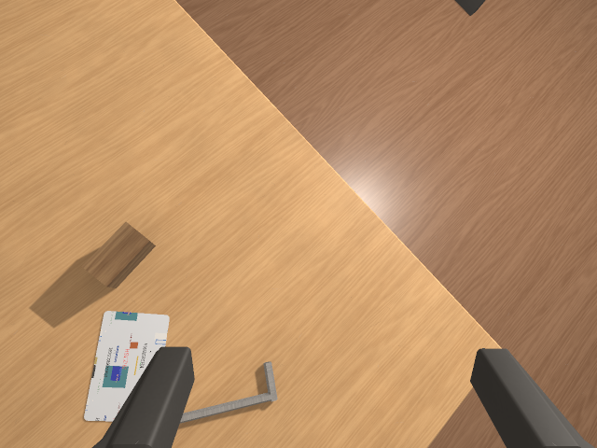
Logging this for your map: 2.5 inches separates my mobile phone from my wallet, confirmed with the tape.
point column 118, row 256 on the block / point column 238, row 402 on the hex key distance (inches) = 6.2
